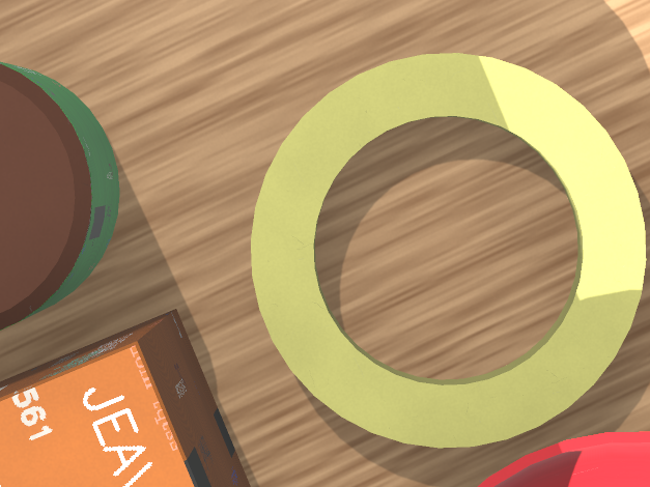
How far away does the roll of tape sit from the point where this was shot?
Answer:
39 inches
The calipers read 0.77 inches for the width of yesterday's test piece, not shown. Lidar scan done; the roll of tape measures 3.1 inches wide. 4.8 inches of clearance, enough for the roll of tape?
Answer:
yes
